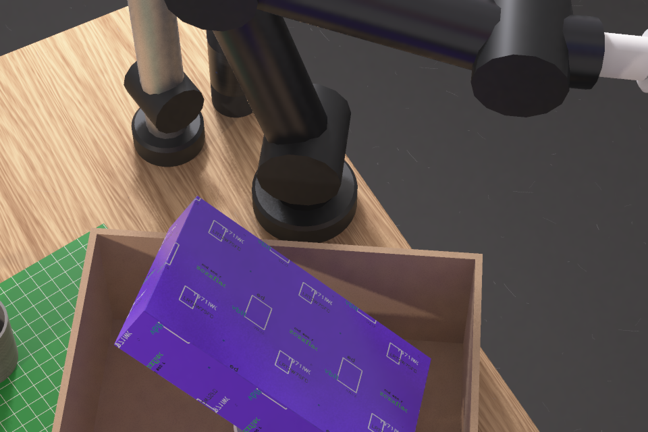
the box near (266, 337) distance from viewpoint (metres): 1.54
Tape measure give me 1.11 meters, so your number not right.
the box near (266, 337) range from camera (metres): 1.11
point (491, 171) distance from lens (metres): 2.14
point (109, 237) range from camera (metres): 1.22
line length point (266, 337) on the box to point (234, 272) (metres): 0.05
